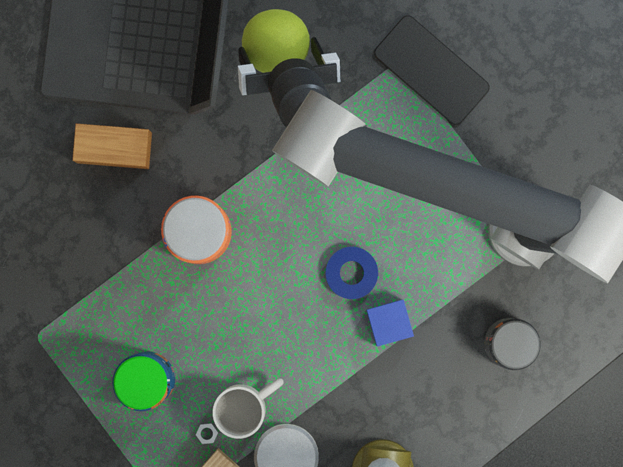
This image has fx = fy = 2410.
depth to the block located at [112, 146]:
315 cm
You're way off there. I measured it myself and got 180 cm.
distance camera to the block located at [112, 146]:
180 cm
